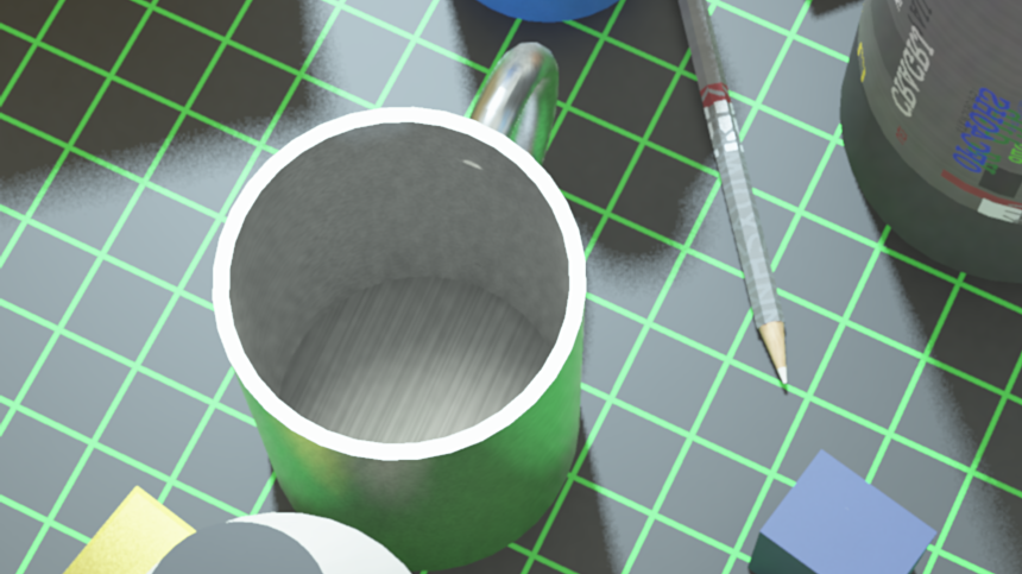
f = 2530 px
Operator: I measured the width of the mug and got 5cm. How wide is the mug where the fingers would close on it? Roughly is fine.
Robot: 5cm
